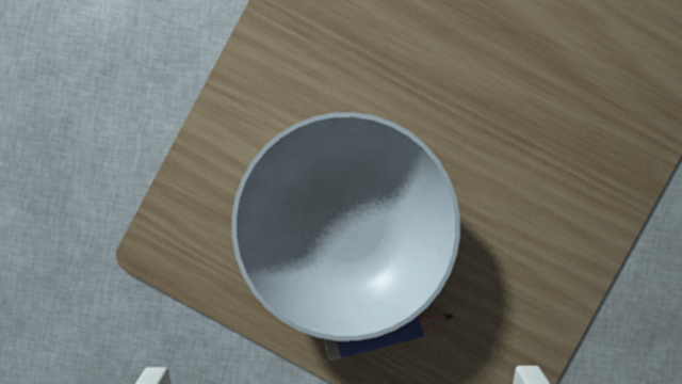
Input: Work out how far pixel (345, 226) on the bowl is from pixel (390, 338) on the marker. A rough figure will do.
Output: 9 cm
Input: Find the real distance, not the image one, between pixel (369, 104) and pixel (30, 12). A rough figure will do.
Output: Somewhere around 27 cm.
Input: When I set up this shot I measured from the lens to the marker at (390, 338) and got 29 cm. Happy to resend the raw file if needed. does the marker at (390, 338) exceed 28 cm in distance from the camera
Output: Yes
